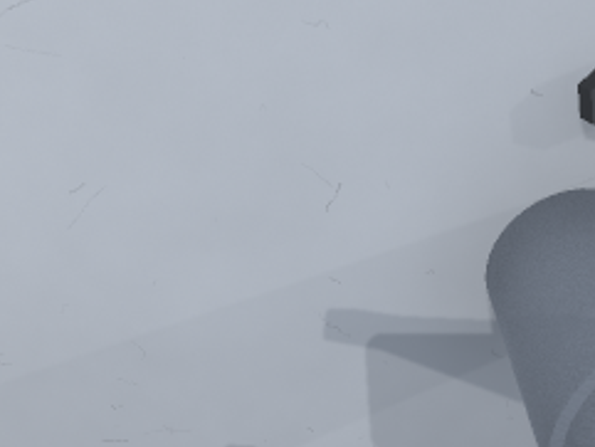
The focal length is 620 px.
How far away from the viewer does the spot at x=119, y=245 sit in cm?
Approximately 19.3 cm.
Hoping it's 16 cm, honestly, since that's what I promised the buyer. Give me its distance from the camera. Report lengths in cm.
Roughly 19.3 cm.
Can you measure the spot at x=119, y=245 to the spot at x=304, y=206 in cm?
Close to 6 cm.
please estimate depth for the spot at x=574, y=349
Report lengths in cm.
It's about 13.2 cm away.
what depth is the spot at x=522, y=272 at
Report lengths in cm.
It's 17.2 cm away.
